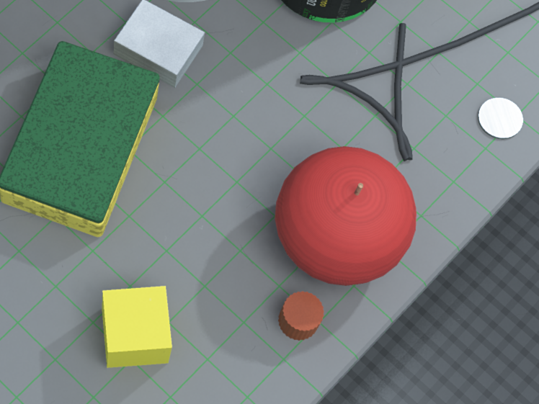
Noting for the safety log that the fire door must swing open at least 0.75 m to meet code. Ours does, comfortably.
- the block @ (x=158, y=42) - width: 0.04 m
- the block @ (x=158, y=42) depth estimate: 0.76 m
